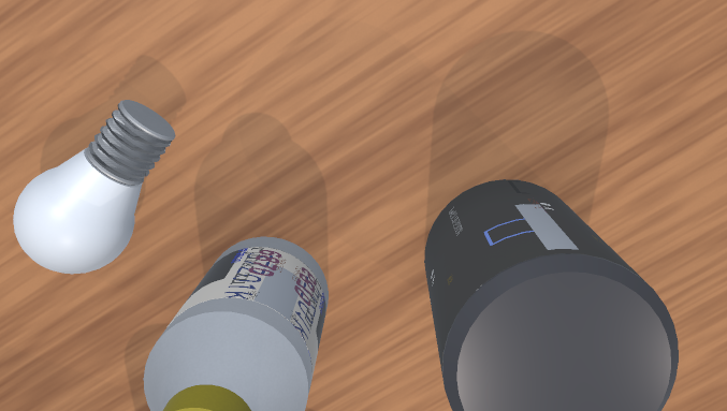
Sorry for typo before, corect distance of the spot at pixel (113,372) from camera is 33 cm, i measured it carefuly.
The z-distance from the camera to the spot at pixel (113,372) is 33 cm.
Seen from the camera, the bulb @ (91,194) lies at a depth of 26.6 cm.
